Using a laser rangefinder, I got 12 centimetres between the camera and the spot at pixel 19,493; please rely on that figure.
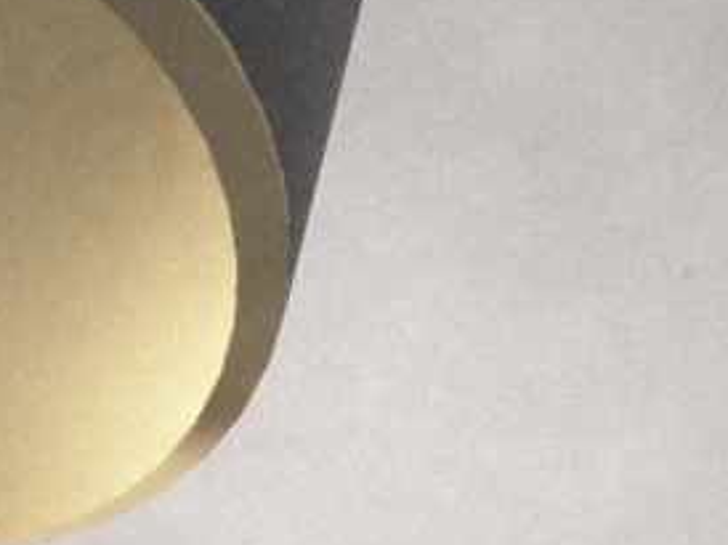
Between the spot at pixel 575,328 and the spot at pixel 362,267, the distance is 3.6 centimetres.
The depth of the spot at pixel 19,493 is 12 centimetres.
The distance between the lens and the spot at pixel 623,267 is 21.7 centimetres.
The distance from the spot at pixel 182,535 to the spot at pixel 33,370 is 14.3 centimetres.
